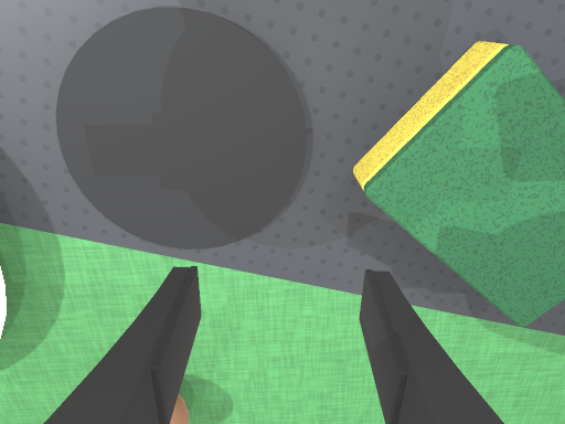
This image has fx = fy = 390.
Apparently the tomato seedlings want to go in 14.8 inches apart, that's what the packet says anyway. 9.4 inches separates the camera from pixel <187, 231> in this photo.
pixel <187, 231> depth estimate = 9.4 inches
